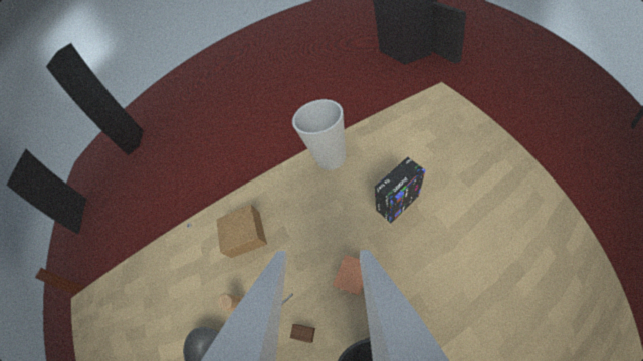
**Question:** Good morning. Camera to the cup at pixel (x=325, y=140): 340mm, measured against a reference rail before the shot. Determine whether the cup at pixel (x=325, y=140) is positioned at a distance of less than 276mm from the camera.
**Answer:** no

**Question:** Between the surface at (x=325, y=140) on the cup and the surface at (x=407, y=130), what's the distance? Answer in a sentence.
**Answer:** Measured point to point, the surface at (x=325, y=140) on the cup and the surface at (x=407, y=130) are 193mm apart.

